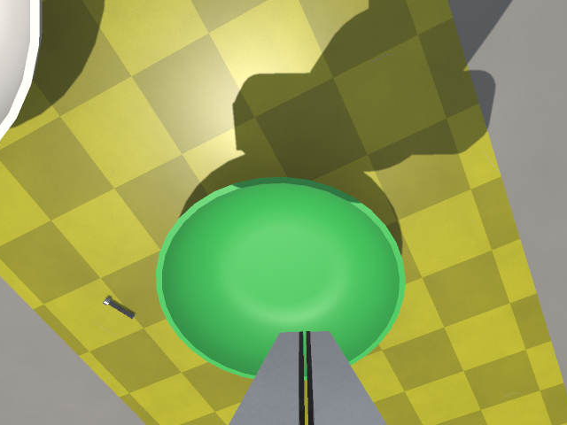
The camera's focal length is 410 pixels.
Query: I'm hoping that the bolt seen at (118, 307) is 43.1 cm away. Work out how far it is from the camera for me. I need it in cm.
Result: 25.9 cm
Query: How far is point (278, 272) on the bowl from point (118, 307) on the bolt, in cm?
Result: 10.2 cm
